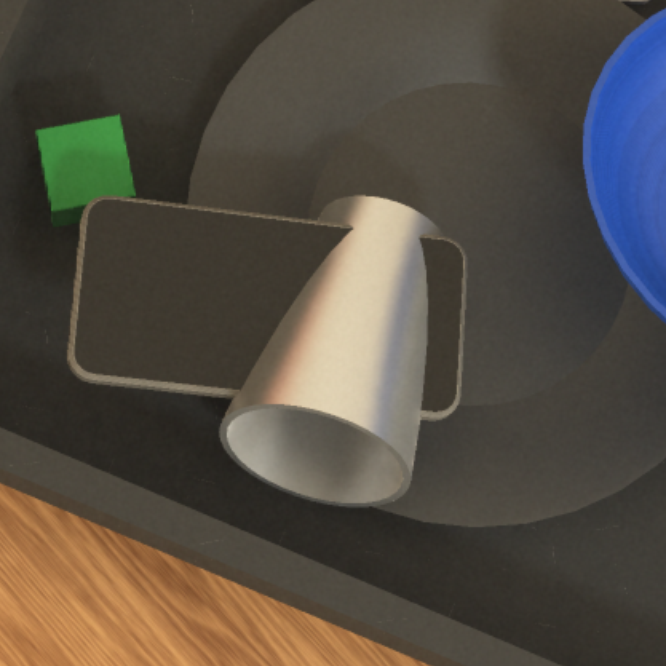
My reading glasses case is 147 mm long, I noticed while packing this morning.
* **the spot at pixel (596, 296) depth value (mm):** 1070
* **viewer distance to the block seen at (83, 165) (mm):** 1029
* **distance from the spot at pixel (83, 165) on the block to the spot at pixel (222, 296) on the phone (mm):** 85
